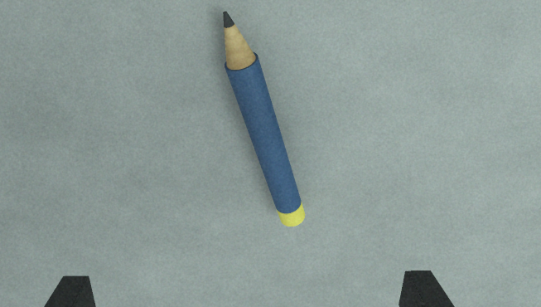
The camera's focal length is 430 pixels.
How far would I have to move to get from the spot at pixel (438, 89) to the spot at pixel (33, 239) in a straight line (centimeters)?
Around 27 centimeters.

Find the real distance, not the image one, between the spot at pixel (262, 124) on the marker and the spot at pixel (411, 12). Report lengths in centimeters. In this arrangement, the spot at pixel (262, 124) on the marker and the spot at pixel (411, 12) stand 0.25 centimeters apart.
Roughly 7.7 centimeters. The 0.25 centimeters figure must have the wrong number or unit.

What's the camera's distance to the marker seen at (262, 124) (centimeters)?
Around 19.6 centimeters.

